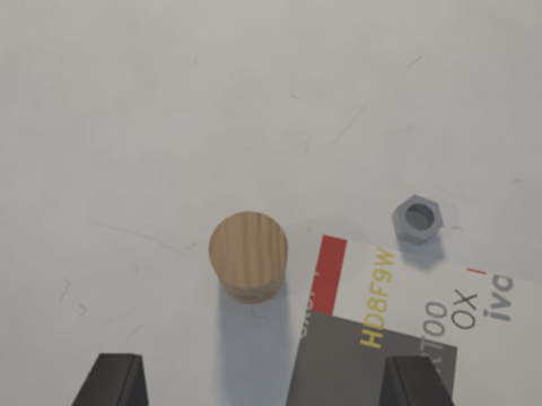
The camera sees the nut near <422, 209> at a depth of 8.8 inches.
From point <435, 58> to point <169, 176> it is 6.1 inches.
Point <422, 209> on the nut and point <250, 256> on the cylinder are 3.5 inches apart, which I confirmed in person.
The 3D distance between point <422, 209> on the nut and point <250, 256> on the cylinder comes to 3.5 inches.
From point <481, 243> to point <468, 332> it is 1.6 inches.
